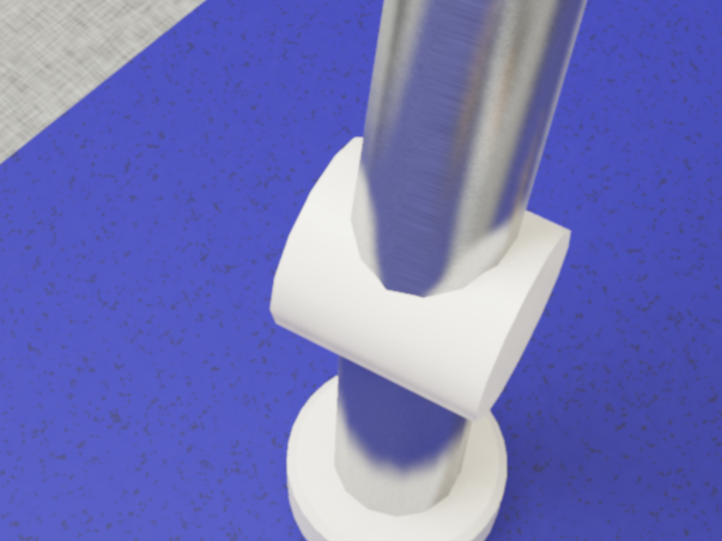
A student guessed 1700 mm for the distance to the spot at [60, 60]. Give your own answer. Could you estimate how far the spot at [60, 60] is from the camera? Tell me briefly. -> Its depth is about 2013 mm.
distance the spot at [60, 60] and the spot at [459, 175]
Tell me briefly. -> About 1612 mm.
